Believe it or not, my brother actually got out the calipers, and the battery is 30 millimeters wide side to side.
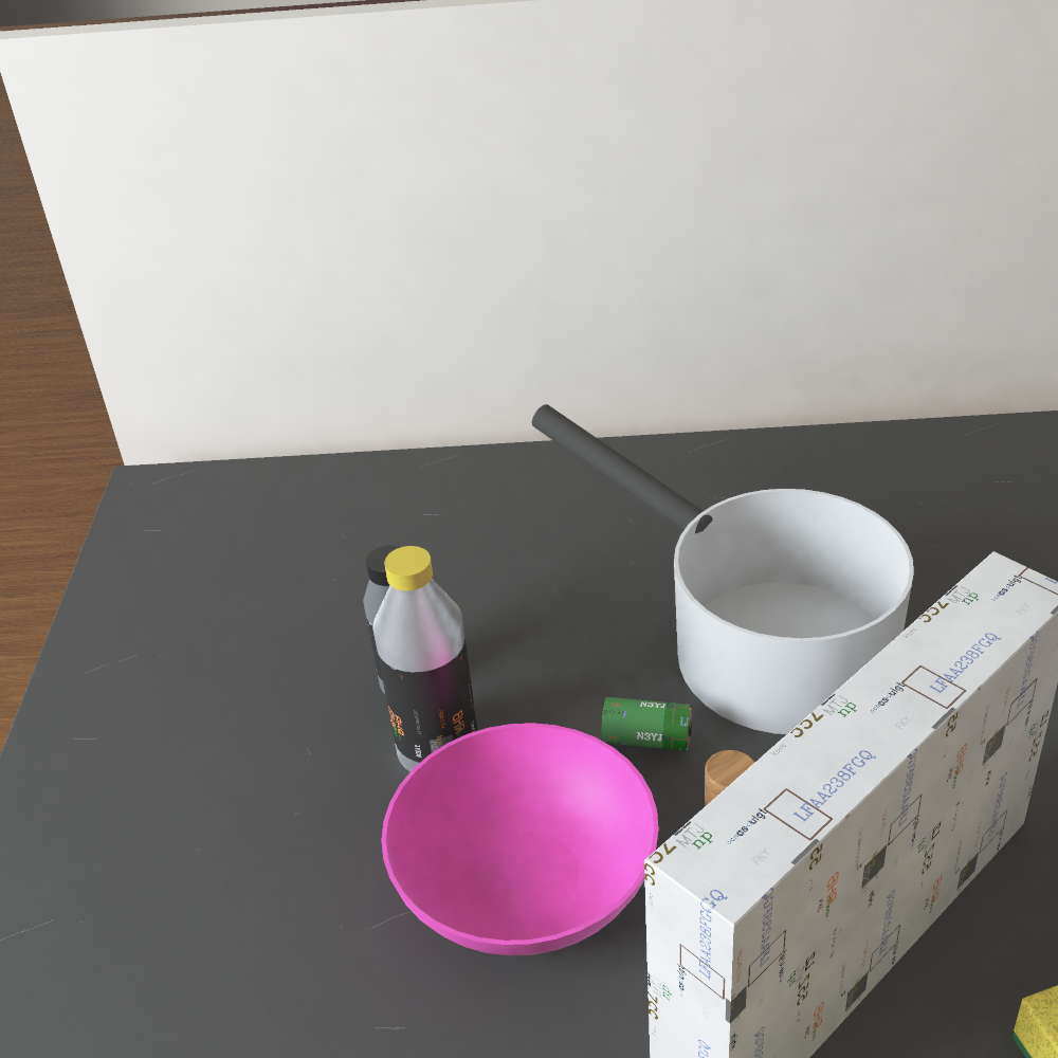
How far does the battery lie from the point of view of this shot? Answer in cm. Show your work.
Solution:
True size = 3.0 cm (given)
Edge pixels: (644, 746), (648, 700)
Apparent size = √((648 - 644)² + (746 - 700)²) = 46 px
Focal length ≈ 1370 px
Depth = focal length · true size / apparent size = 1370 · 3.0 / 46 = 89.3 cm
